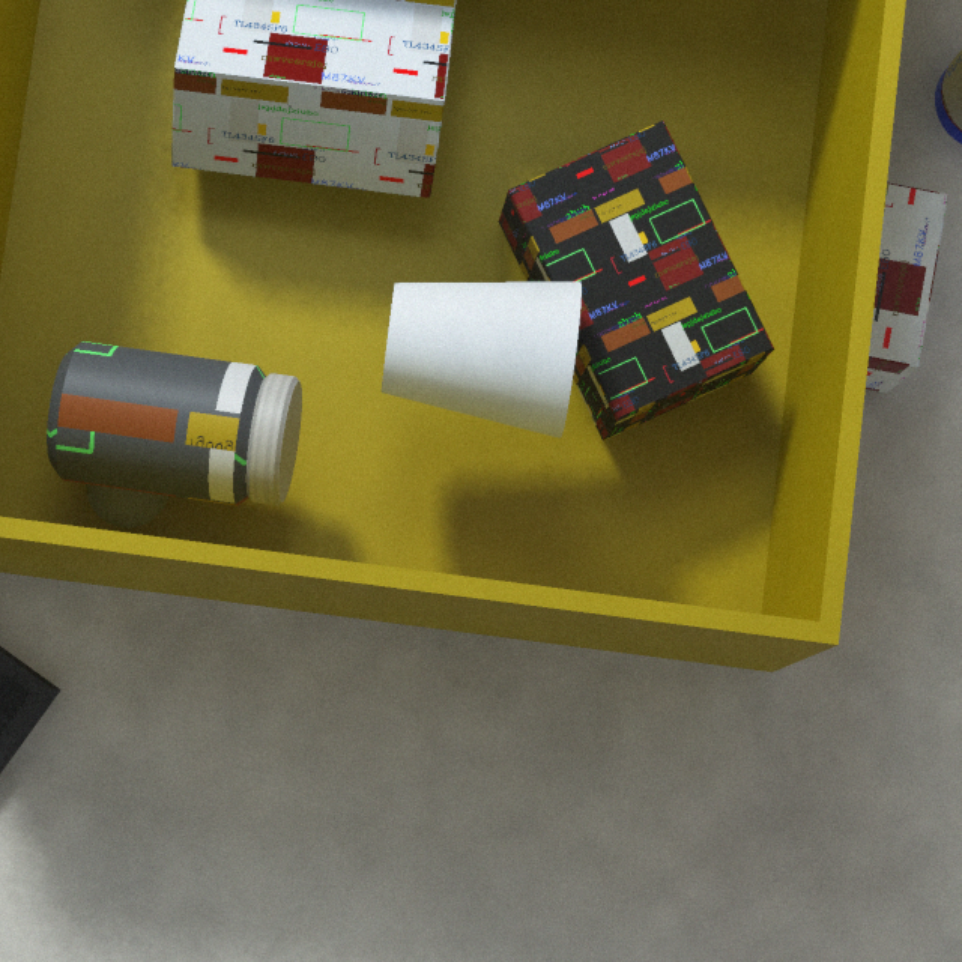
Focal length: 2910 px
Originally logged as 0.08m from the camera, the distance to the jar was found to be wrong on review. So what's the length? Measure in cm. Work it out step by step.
Distance from the camera ≈ 131.6 cm
Edges: (50, 407), (297, 442)
Span in pixels = √((297 − 50)² + (442 − 407)²) = 249 px
True span = distance from the camera × span in pixels ÷ focal length = 131.6 × 249 ÷ 2910 = 11.3 cm
